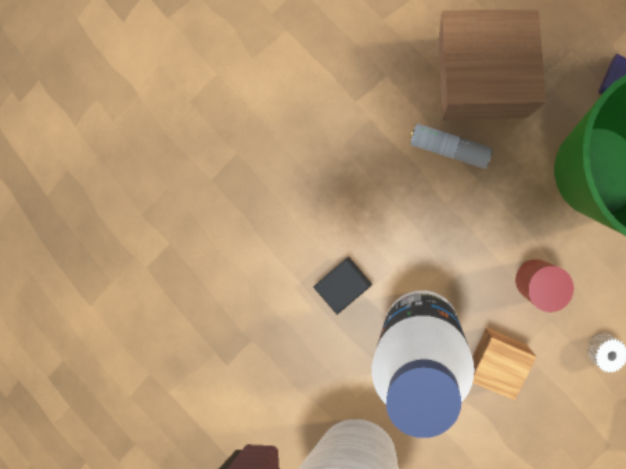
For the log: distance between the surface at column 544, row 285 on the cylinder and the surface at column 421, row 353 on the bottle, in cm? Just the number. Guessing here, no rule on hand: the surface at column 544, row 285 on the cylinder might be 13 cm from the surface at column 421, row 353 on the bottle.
11
